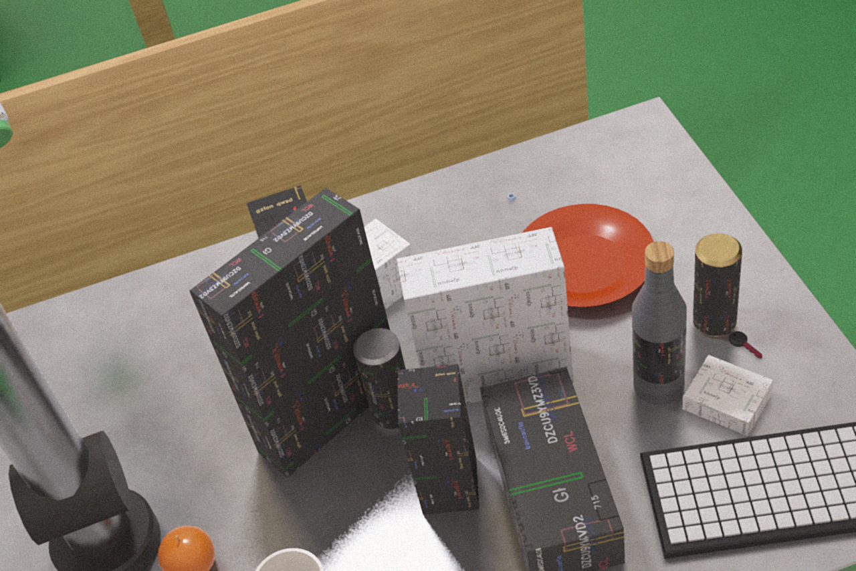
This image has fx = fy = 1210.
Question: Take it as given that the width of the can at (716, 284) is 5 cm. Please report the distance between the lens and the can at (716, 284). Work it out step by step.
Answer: True size = 5.0 cm (from the question)
Edge pixels: (694, 284), (739, 285)
Size in pixels = sqrt((739 - 694)^2 + (285 - 284)^2) = 45 px
Distance = focal length * true size / size in pixels = 1210 * 5.0 / 45 = 134.4 cm
